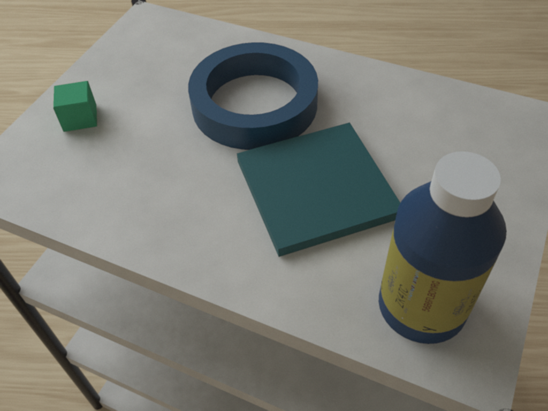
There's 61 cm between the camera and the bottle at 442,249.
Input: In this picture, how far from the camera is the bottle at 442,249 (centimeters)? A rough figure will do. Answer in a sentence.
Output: I'll go with the given 61 cm.
